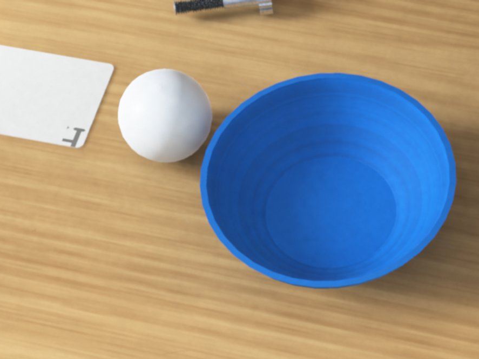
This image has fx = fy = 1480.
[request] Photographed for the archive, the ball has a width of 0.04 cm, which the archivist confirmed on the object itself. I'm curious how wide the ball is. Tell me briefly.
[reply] Roughly 0.04 metres. The 0.04 cm figure must have the wrong number or unit.
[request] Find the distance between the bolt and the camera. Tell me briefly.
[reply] Estimated at 0.78 metres.
